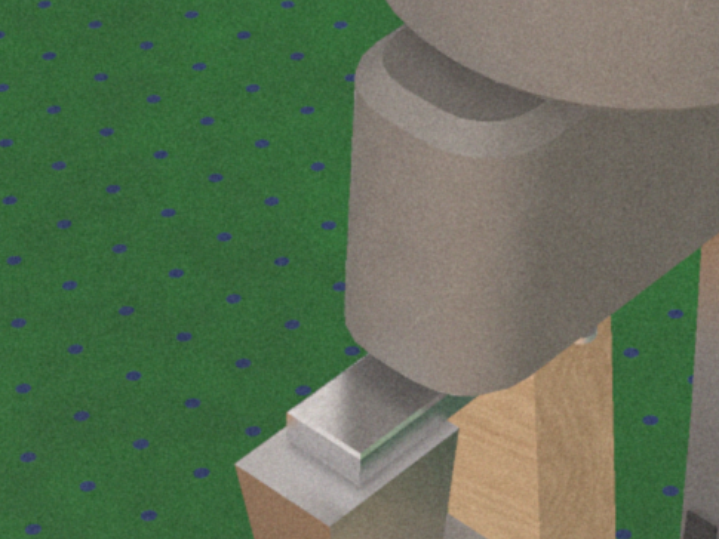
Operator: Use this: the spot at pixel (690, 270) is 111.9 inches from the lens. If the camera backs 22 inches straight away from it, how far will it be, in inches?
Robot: 133.9 inches
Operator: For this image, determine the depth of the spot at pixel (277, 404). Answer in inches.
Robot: 107.9 inches
